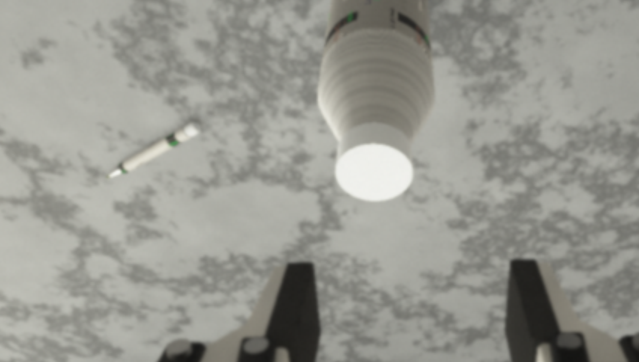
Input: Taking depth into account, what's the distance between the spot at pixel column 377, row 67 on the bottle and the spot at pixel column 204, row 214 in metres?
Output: 0.287
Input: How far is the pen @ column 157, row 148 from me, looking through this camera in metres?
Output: 0.444
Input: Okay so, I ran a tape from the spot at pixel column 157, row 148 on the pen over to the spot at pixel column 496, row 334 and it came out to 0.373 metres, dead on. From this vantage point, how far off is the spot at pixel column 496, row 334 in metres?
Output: 0.591
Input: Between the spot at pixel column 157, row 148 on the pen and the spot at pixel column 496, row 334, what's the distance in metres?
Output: 0.373
